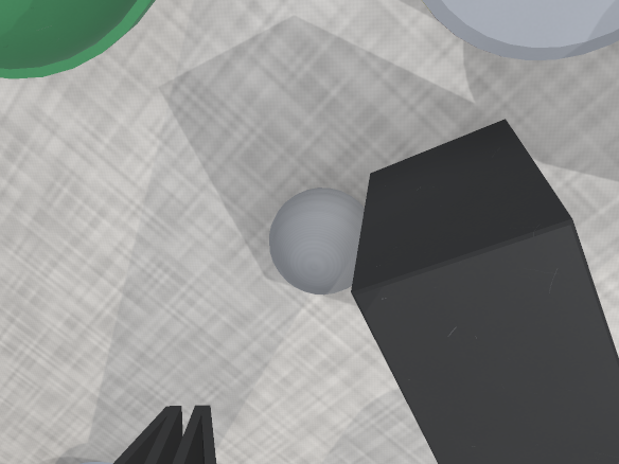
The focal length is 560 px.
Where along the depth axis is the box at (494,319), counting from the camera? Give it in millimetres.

approx. 133 millimetres

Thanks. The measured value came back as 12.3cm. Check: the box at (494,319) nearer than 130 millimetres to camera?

yes

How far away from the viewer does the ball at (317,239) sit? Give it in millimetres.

approx. 176 millimetres

